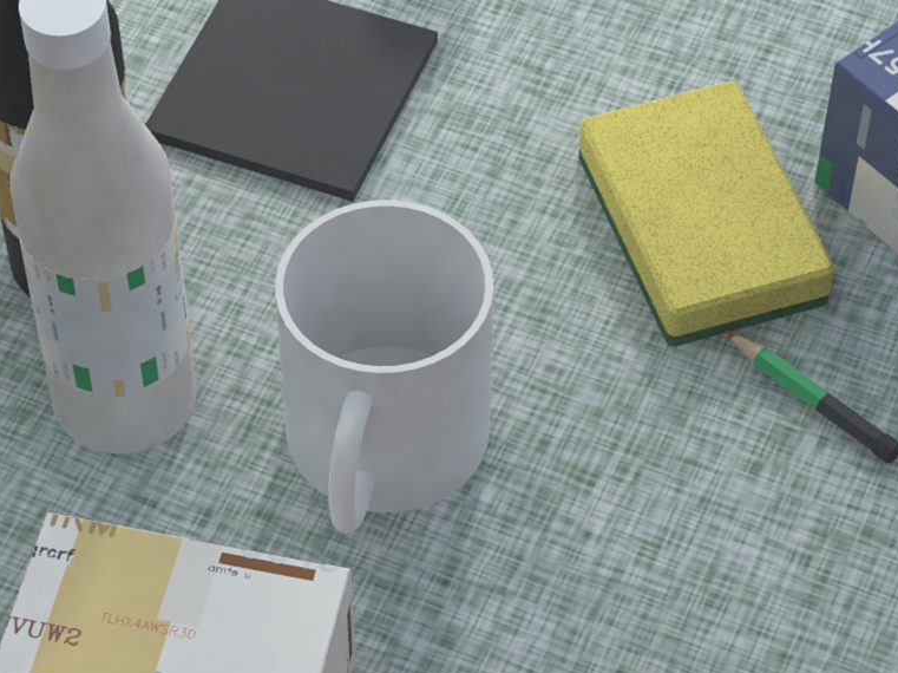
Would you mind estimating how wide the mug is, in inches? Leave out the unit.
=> 3.2
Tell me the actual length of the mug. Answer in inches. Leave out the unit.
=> 4.9
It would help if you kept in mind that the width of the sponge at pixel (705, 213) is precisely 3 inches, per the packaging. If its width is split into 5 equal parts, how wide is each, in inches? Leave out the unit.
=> 0.6
